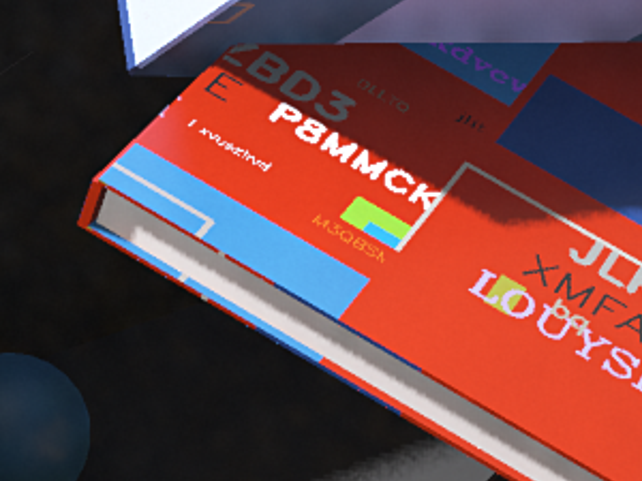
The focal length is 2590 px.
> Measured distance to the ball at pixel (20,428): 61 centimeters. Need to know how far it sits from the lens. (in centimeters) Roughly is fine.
61
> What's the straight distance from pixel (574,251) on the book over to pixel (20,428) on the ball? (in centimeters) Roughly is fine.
21
